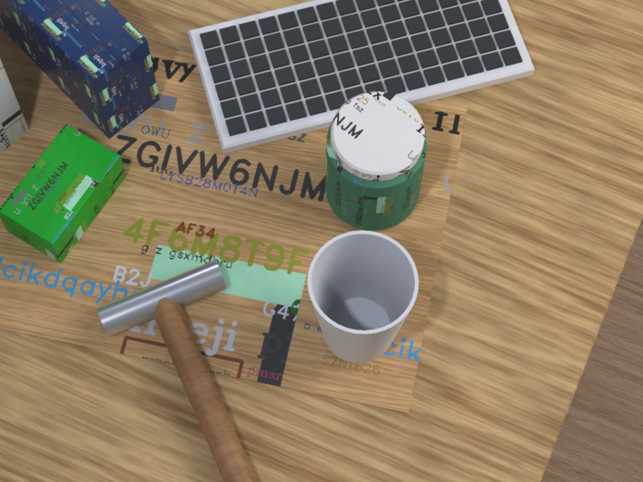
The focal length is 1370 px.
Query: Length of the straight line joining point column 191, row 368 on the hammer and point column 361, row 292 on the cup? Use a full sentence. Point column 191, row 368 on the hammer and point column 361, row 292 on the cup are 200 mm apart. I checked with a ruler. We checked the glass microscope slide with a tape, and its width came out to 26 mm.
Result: Measured in 3D, the distance from point column 191, row 368 on the hammer to point column 361, row 292 on the cup is 200 mm.
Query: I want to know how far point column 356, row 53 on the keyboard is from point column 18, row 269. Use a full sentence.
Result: From point column 356, row 53 on the keyboard to point column 18, row 269 it is 455 mm.
